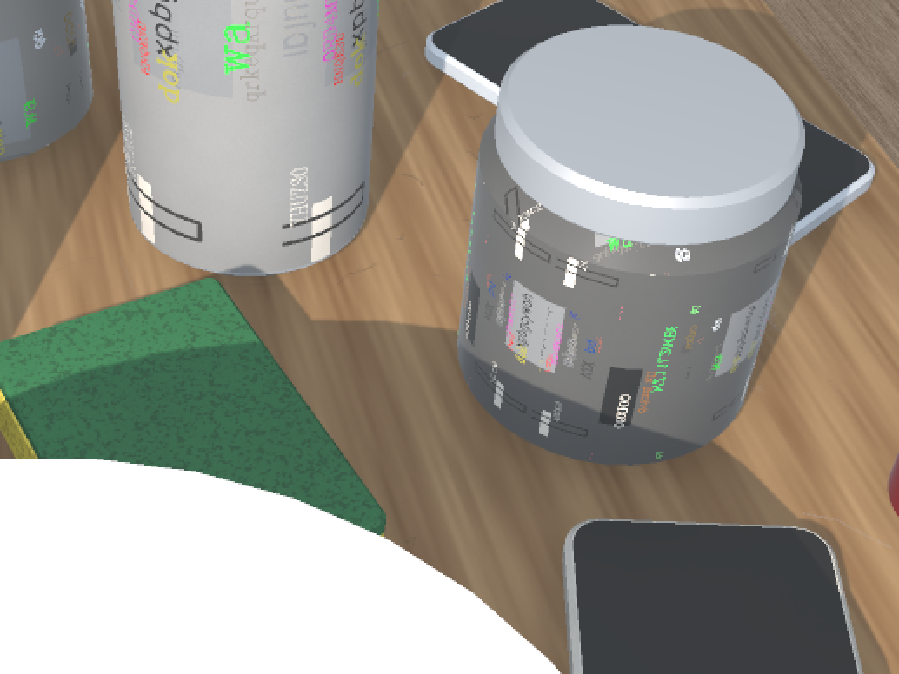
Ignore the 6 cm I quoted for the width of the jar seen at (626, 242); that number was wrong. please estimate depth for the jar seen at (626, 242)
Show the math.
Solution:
Physical size: about 8.2 cm
Opposite edges: (474, 201), (776, 288)
Apparent size = sqrt((776 - 474)^2 + (288 - 201)^2) = 314 px
Focal length: about 1530 px
Distance = focal length * physical size / apparent size = 1530 * 8.2 / 314 = 40.0 cm
